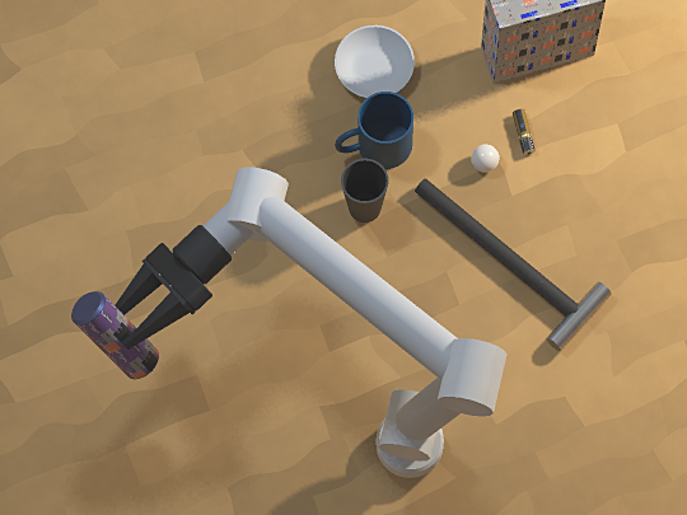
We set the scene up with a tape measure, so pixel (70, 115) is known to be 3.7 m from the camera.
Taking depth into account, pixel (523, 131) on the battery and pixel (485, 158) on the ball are 0.08 m apart.
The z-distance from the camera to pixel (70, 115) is 3.7 m.
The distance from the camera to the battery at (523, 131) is 3.66 m.
